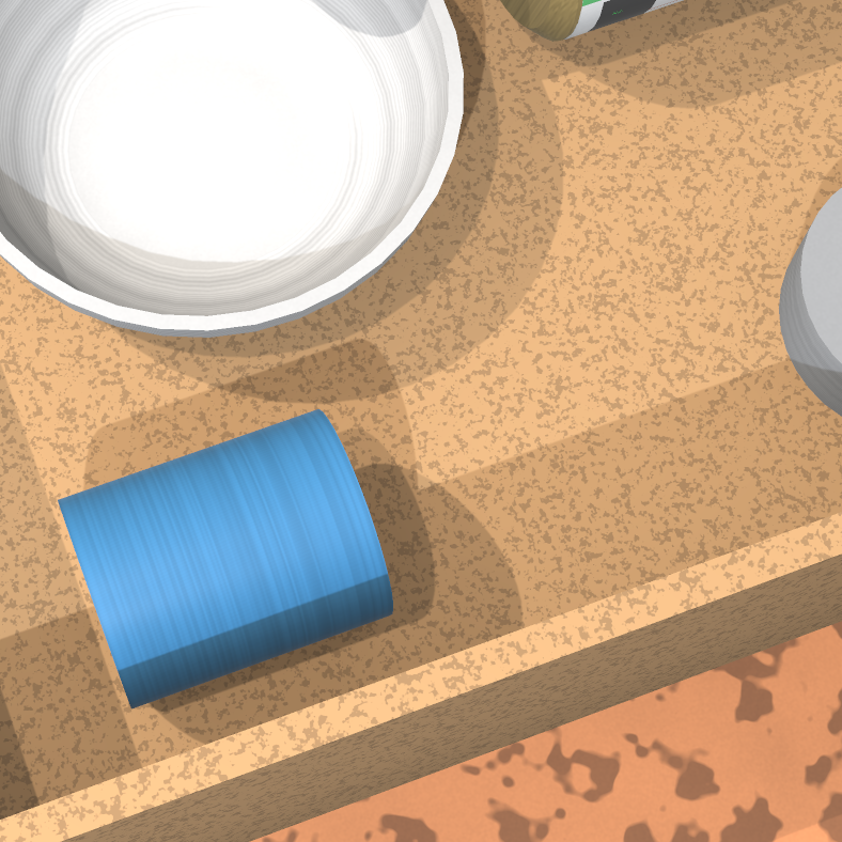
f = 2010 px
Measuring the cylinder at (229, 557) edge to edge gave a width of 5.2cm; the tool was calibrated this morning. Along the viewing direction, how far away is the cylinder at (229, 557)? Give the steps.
Actual size = 5.2 cm, as given
Opposite edges: (95, 604), (368, 508)
Size in the image = √((368 − 95)² + (604 − 508)²) = 289 px
Distance from the camera = focal length × actual size / size in the image = 2010 × 5.2 / 289 = 36.2 cm
